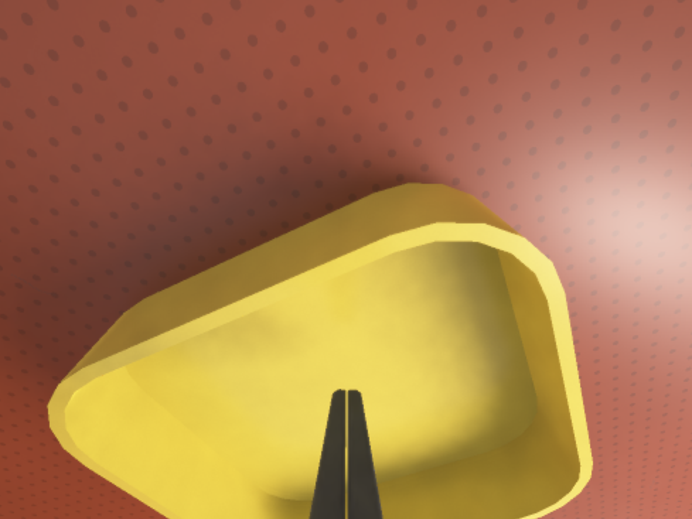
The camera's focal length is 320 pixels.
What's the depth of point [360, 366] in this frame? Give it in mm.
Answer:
158 mm
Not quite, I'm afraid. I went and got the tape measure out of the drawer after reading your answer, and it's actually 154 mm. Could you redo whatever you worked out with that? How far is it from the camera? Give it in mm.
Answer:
154 mm
